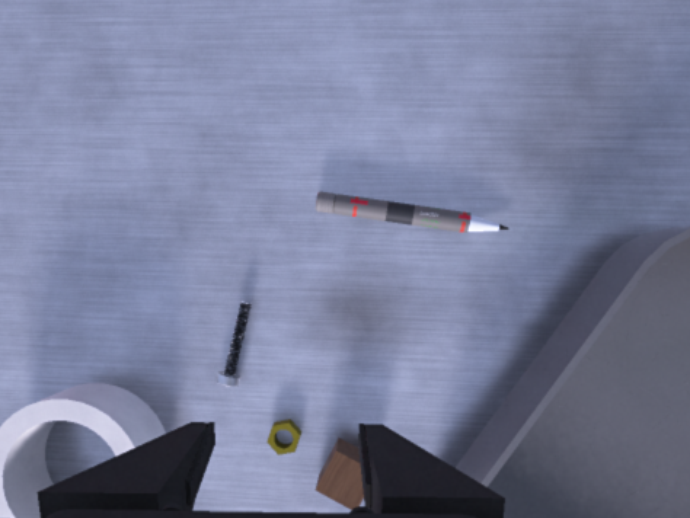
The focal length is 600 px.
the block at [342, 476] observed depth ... 36.1 cm
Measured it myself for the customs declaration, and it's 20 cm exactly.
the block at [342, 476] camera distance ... 20 cm
